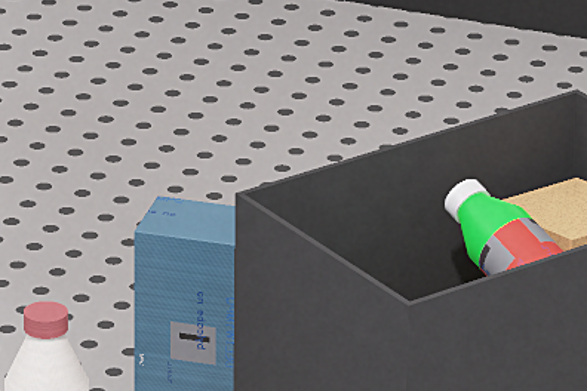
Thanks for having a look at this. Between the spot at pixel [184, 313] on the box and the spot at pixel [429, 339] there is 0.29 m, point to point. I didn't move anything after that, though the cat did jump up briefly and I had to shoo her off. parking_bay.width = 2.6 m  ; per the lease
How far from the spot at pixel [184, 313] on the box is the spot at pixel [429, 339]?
0.29 m.
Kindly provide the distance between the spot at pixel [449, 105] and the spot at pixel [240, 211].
0.66 m.
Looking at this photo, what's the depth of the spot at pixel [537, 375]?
3.2 m.
